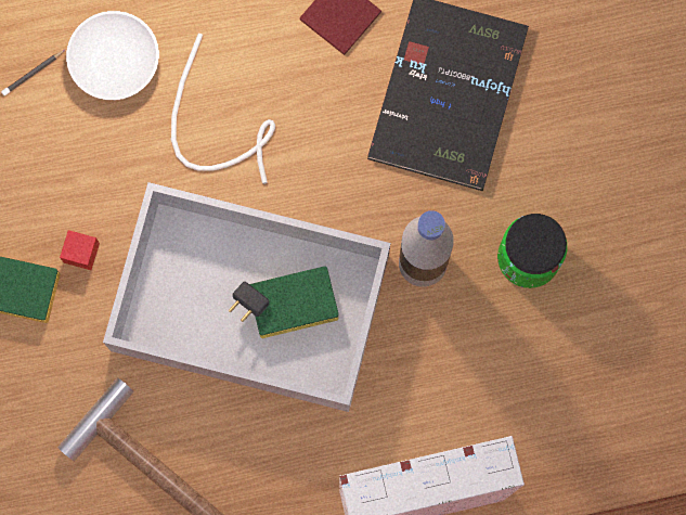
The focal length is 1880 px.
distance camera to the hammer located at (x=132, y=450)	2.25 meters
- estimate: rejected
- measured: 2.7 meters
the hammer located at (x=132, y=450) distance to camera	2.7 meters
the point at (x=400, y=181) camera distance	2.81 meters
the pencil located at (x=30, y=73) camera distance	2.83 meters
